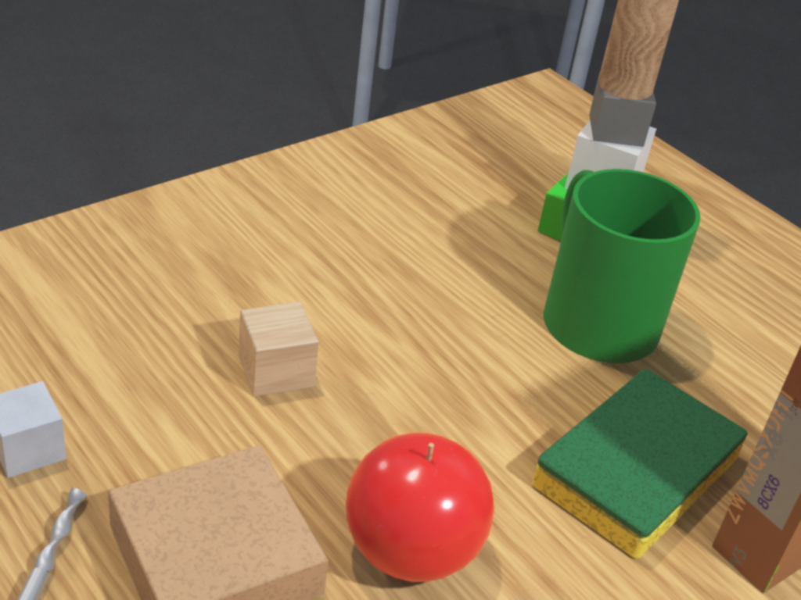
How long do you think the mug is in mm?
125 millimeters

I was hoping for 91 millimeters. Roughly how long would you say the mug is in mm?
125 millimeters

